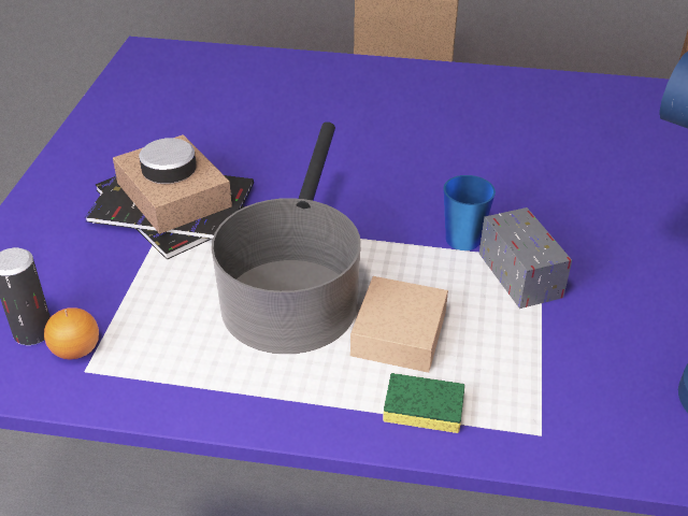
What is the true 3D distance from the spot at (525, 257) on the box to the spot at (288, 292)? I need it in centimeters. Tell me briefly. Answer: Roughly 34.7cm.
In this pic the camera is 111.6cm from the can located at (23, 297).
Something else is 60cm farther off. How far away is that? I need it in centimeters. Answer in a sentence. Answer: That would be 171.6cm.
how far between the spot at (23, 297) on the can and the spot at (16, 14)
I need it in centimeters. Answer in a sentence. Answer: It comes to 324.5cm.
